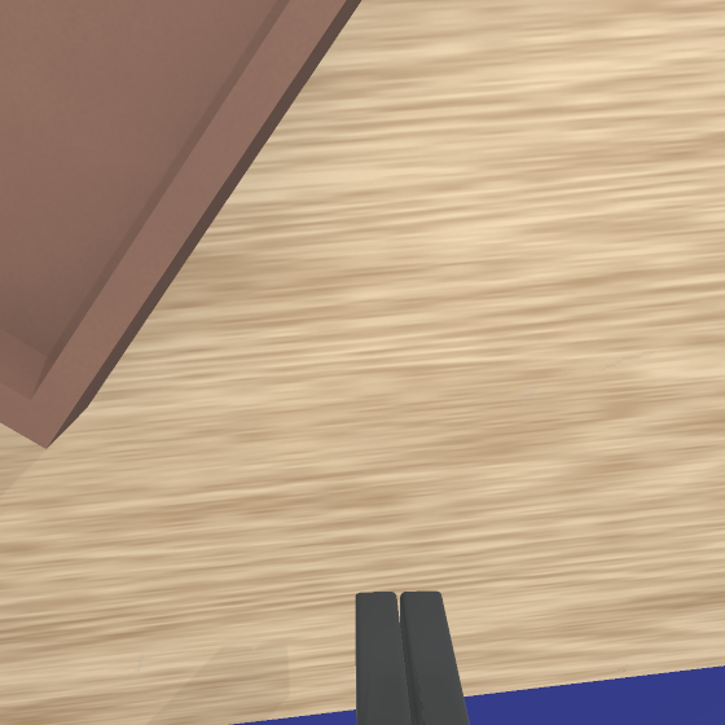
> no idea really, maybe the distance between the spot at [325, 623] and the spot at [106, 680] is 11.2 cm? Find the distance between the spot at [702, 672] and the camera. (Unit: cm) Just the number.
16.2
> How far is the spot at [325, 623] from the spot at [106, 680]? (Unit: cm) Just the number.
5.5
